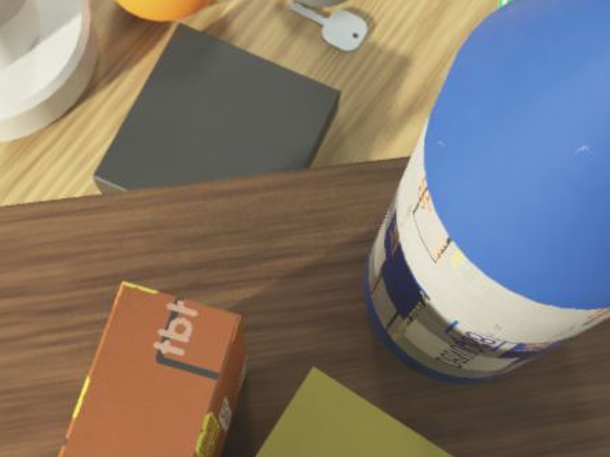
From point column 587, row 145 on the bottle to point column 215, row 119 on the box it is 37.5 centimeters.
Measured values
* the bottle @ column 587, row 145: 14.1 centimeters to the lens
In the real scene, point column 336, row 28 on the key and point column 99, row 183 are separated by 17.3 centimeters, point to point.
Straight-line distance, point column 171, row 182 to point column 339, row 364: 22.7 centimeters.
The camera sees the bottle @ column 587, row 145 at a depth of 14.1 centimeters.
